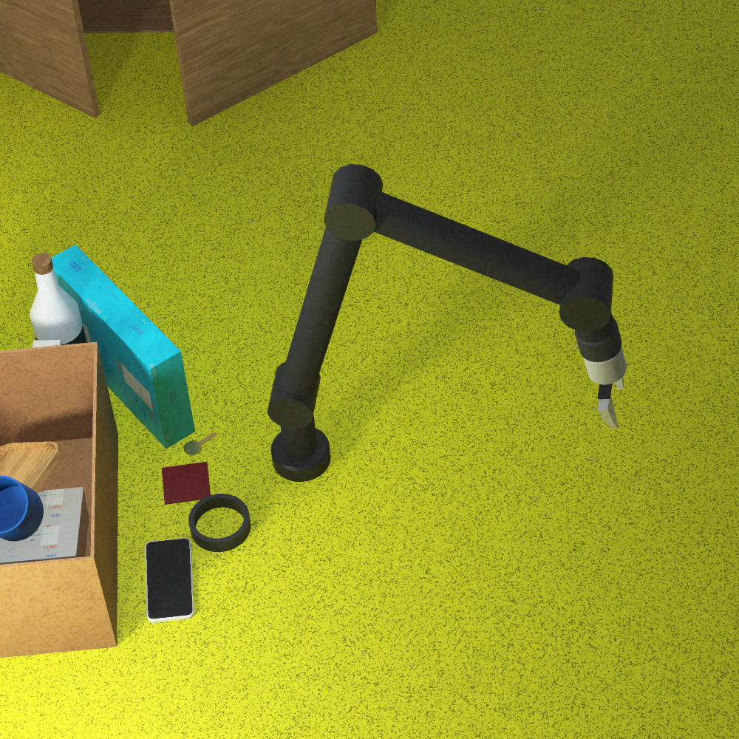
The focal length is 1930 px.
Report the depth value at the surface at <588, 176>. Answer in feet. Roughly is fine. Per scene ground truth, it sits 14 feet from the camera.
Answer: 14 feet from the camera.
